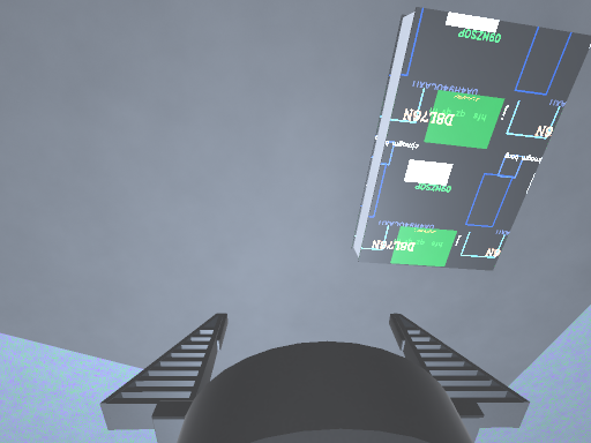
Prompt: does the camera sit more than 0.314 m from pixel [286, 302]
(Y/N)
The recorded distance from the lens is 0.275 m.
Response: N

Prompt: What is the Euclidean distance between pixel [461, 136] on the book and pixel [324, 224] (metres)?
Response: Straight line: 0.111 m.

